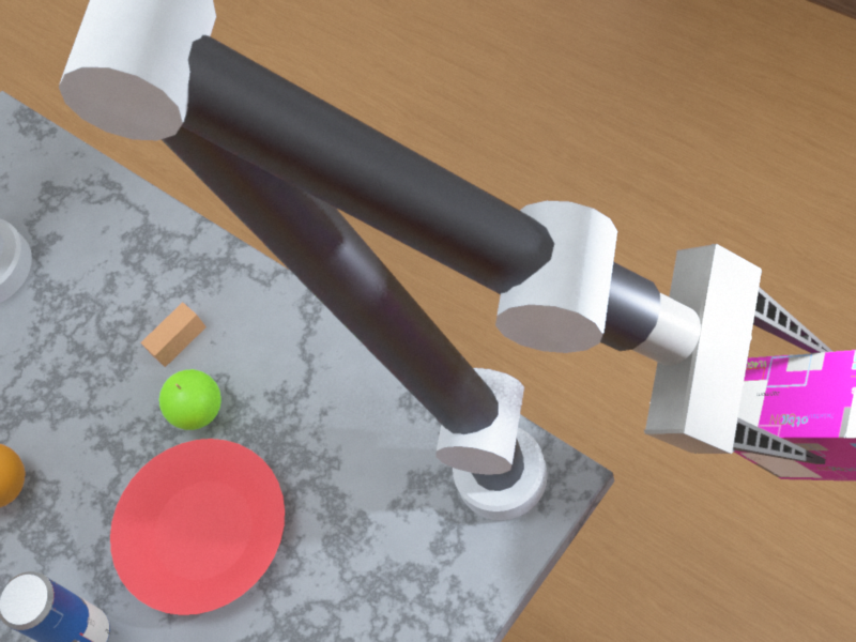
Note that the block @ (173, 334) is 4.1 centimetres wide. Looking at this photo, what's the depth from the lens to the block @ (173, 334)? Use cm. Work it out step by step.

Actual size = 4.1 cm (as stated)
Edge pixels: (162, 323), (185, 346)
Size in pixels = sqrt((185 - 162)^2 + (346 - 323)^2) = 33 px
Focal length ≈ 1280 px
Distance from the camera = focal length * actual size / size in pixels = 1280 * 4.1 / 33 = 159.0 cm
